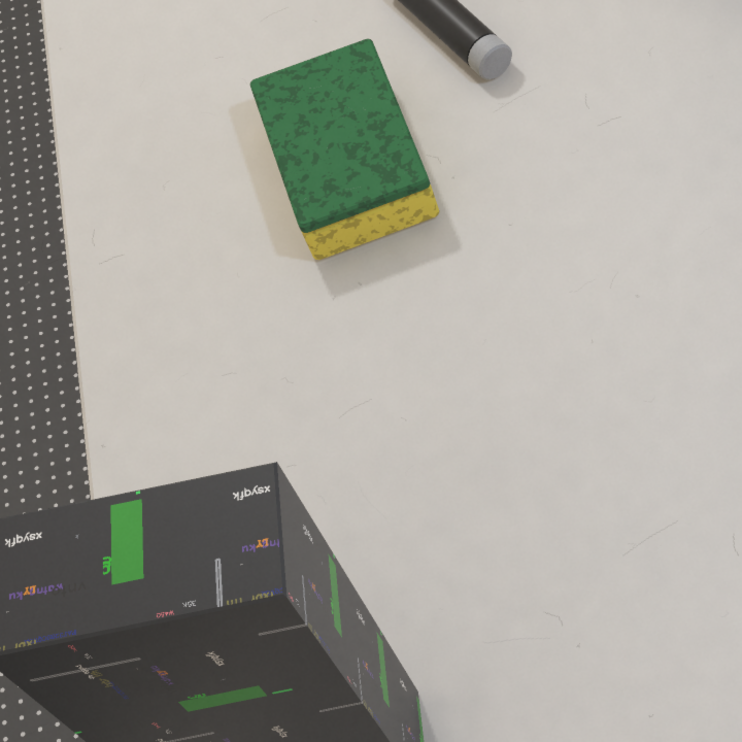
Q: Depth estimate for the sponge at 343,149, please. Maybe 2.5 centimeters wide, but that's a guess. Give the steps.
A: Physical span ≈ 5.7 cm
Opposite edges: (280, 171), (406, 125)
Span in pixels = sqrt((406 - 280)^2 + (171 - 125)^2) = 134 px
Focal length ≈ 1620 px
Distance from the camera = focal length * physical span / span in pixels = 1620 * 5.7 / 134 = 68.9 cm
